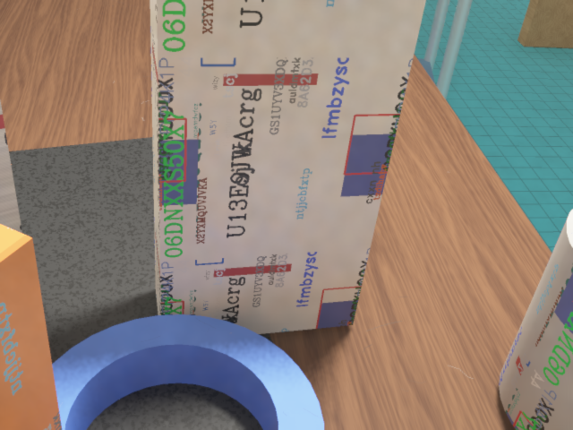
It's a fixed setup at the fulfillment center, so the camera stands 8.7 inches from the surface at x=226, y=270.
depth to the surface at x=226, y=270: 8.7 inches
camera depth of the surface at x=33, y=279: 3.7 inches
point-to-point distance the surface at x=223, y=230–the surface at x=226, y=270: 0.6 inches
